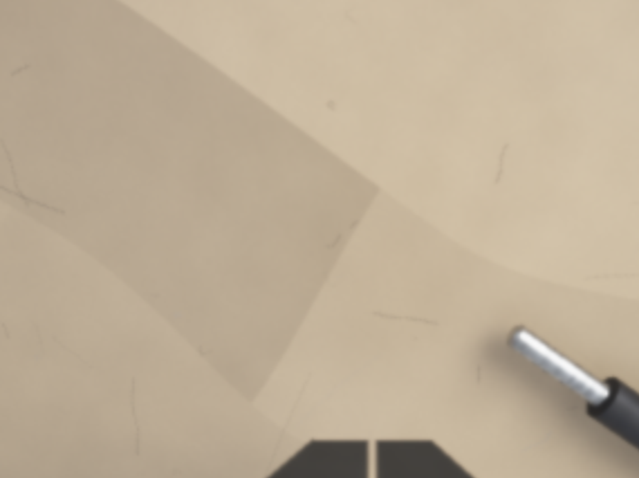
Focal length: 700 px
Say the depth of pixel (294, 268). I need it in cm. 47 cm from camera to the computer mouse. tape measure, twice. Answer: 11
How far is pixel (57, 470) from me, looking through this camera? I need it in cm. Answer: 12.6
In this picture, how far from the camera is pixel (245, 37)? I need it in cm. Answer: 10.2
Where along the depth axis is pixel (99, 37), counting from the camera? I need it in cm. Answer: 10.5
